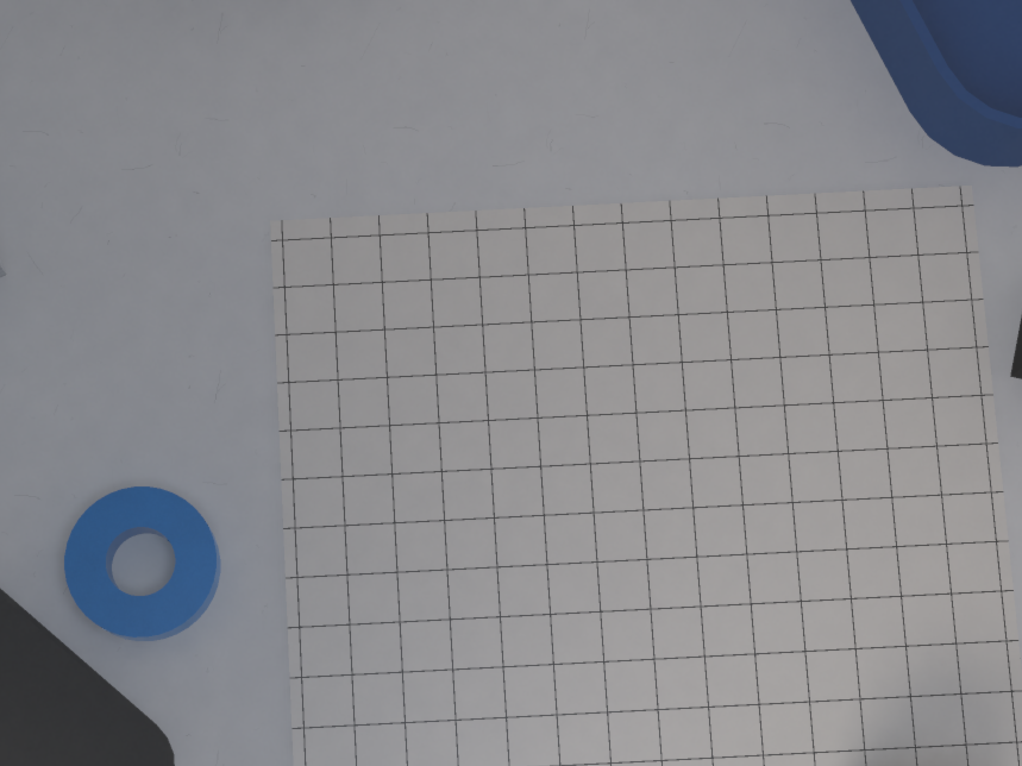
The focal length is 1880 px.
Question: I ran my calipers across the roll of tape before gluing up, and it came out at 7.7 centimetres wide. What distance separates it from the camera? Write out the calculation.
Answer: Actual span = 7.7 cm (from the question)
Endpoints: (87, 509), (197, 619)
Span in the image = √((197 − 87)² + (619 − 509)²) = 156 px
Depth = focal length × actual span / span in the image = 1880 × 7.7 / 156 = 92.8 cm
